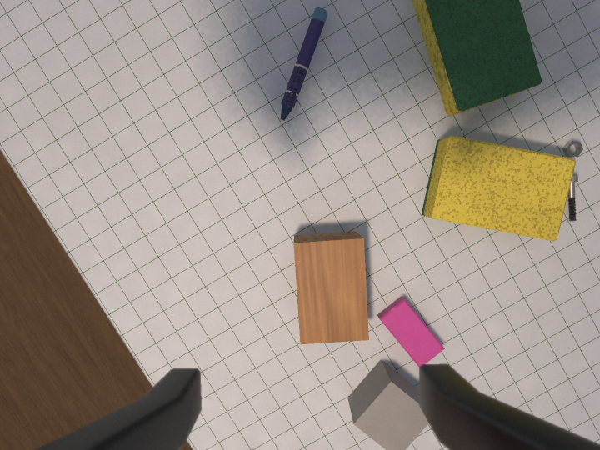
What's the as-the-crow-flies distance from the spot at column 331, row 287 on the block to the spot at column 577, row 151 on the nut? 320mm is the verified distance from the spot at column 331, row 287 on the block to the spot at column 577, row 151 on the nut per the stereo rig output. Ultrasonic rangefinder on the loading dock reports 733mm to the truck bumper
320mm.
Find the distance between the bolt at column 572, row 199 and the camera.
About 527mm.
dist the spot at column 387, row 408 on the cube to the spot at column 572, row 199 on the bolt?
About 311mm.
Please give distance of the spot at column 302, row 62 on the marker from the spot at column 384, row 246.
About 225mm.
